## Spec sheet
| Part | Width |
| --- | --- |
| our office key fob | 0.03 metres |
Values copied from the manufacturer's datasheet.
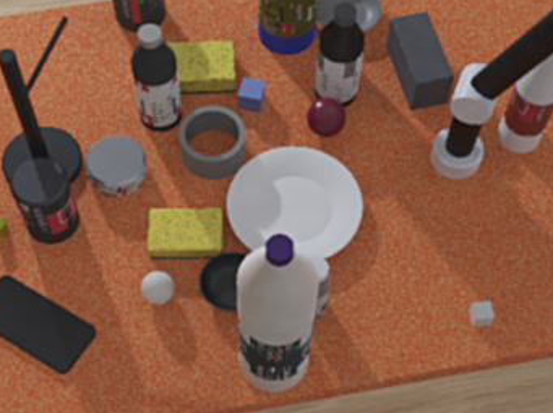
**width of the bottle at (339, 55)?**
0.06 metres

